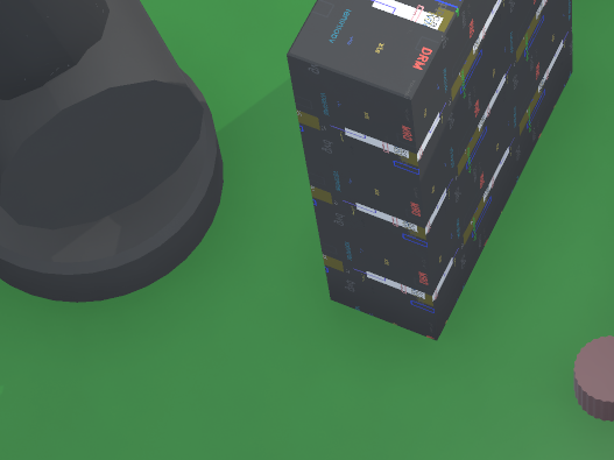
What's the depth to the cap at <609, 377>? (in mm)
1203 mm

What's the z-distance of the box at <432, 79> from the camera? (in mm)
1078 mm

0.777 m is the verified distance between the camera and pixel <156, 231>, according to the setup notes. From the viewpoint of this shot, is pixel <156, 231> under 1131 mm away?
yes

